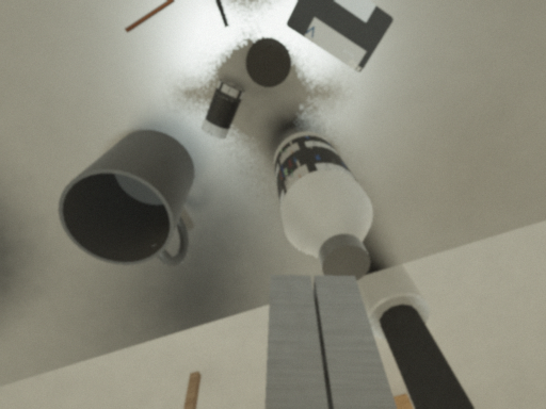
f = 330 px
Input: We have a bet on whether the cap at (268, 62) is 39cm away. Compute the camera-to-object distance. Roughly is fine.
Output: Looks like 30cm.
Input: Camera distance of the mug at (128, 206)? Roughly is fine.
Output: Estimated at 35cm.
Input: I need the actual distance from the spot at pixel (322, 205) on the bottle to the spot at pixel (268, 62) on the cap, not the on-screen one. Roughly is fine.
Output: Somewhere around 15cm.
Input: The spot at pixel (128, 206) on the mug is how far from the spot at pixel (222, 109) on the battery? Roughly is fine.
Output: Estimated: 15cm.
